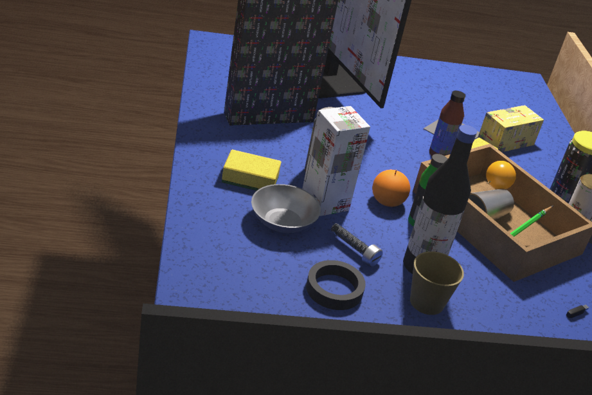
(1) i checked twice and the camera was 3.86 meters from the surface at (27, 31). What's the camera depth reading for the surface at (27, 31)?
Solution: The camera is 3.86 meters from the surface at (27, 31).
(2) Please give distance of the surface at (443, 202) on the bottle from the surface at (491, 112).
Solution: Straight line: 0.57 meters.
